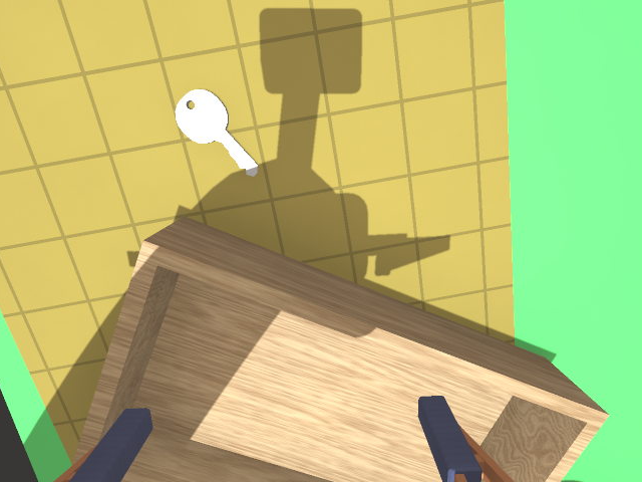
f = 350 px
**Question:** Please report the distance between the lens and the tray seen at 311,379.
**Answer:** 208 mm

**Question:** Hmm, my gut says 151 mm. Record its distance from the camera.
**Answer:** 208 mm

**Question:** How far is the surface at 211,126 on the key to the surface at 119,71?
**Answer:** 47 mm

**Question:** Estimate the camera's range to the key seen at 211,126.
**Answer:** 169 mm

